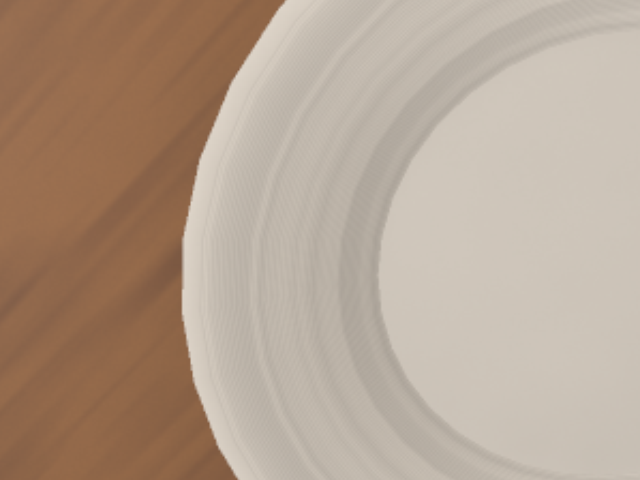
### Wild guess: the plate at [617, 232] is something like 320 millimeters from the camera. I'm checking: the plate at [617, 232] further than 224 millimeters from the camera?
no

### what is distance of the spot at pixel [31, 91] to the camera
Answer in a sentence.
That's 152 millimeters.

